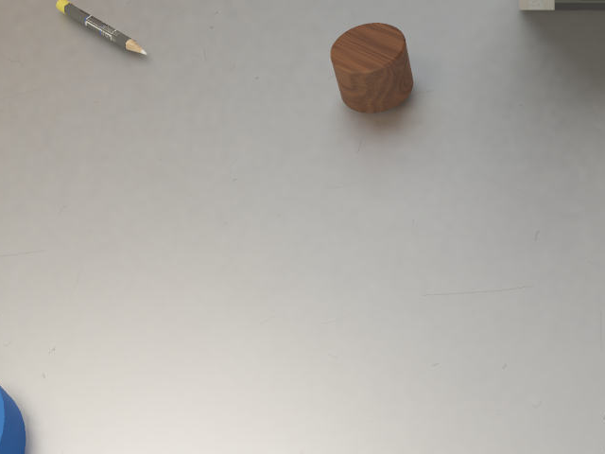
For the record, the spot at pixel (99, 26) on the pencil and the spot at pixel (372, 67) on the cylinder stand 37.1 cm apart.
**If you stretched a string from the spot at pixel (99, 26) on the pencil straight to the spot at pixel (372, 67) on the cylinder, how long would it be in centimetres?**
37.1 cm, going by the figure you gave.

